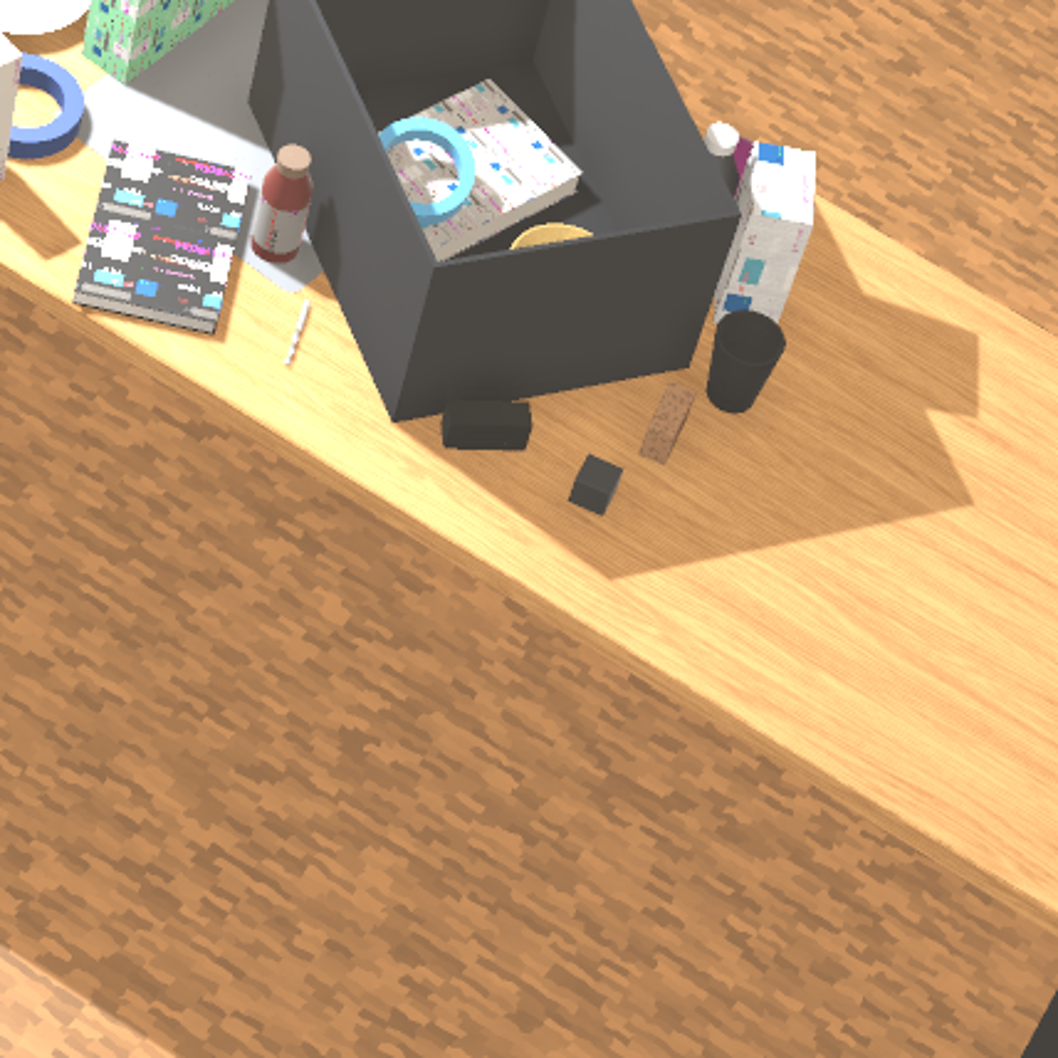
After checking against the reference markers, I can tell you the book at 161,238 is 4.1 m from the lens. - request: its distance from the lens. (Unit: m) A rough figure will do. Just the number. 4.1
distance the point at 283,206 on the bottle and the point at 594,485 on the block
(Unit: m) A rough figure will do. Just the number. 0.4
